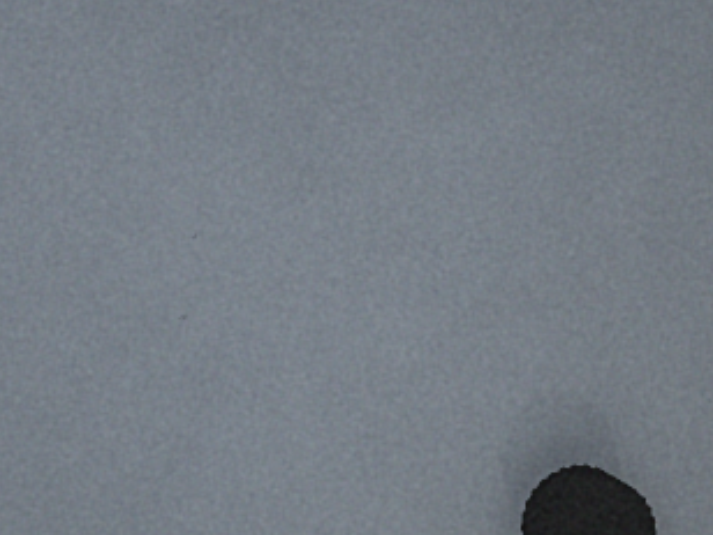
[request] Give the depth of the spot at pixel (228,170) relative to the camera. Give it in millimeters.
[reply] The depth is 225 millimetres.
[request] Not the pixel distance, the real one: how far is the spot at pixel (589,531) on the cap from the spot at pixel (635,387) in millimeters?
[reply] About 48 millimetres apart.
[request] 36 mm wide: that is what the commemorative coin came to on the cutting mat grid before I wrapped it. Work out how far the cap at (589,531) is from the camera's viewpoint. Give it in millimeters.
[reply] It's roughly 232 millimetres from the lens.
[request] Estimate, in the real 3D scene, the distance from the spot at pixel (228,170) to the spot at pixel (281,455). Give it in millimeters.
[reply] I get 80 millimetres.
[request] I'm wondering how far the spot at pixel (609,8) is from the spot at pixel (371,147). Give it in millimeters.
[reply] Roughly 81 millimetres in a straight line.
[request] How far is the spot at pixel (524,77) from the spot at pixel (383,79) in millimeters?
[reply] Looks like 41 millimetres.
